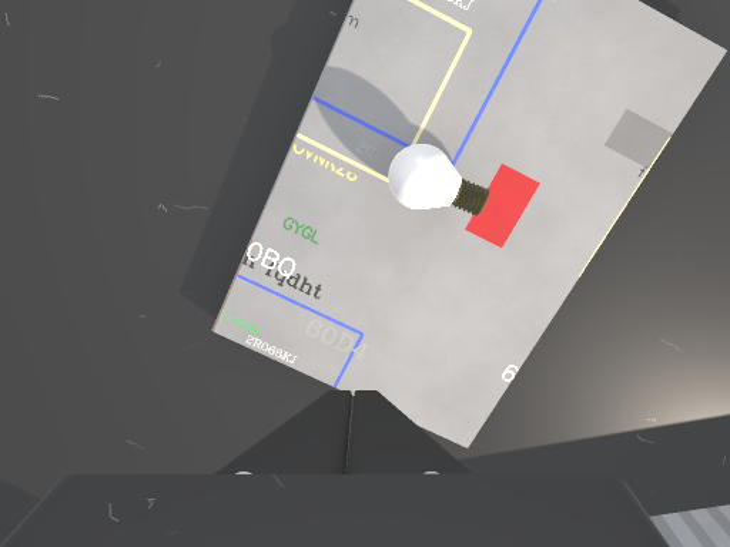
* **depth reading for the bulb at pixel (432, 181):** 8 in.
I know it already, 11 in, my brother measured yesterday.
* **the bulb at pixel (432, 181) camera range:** 11 in.
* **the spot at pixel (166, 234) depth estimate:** 14 in.
